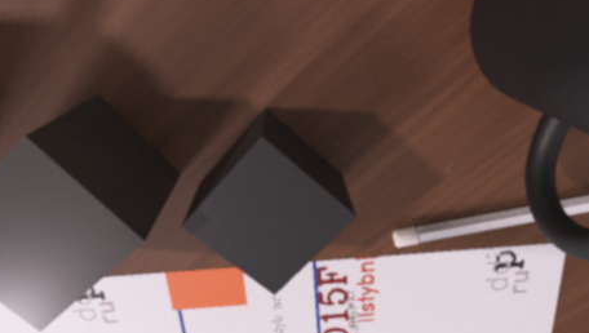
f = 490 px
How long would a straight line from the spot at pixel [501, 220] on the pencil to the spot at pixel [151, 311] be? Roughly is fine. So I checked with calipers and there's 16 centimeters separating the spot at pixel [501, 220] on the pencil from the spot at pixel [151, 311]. 16 centimeters.
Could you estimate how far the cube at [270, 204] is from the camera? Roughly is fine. Around 16 centimeters.
